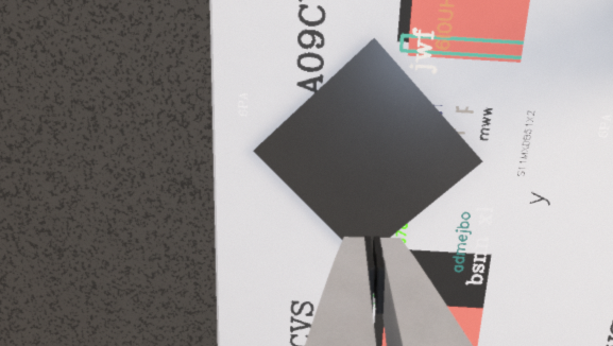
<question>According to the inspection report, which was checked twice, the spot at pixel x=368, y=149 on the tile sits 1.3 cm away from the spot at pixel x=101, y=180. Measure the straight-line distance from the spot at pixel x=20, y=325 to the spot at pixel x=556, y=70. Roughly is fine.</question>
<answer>1.78 metres</answer>
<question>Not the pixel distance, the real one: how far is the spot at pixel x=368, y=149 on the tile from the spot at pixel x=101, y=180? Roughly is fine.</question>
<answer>That 1.3 cm doesn't fit this picture. I'd estimate 1.27 metres.</answer>
